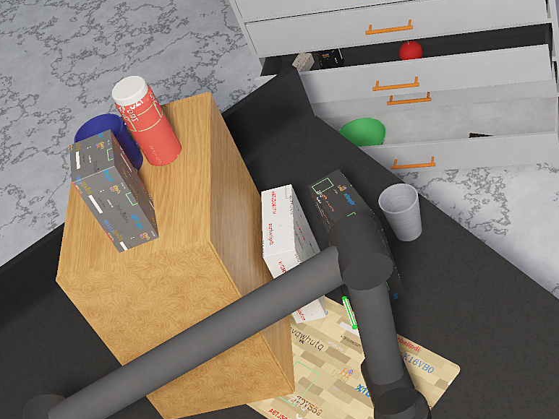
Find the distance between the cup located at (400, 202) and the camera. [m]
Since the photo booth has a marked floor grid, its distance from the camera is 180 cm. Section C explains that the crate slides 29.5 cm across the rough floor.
1.8 m.
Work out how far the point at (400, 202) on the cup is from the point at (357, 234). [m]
0.6 m
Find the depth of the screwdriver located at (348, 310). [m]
1.72 m.
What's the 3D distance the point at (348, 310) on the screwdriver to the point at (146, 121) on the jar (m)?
It comes to 0.55 m.
